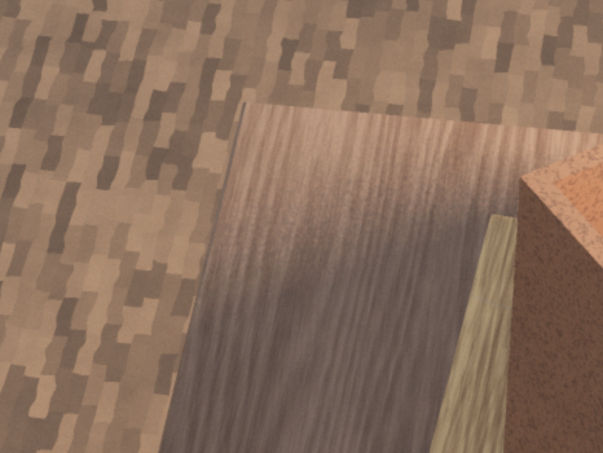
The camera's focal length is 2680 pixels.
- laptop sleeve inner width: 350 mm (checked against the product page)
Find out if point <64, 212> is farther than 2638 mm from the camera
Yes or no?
No.
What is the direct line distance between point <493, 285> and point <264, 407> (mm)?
122
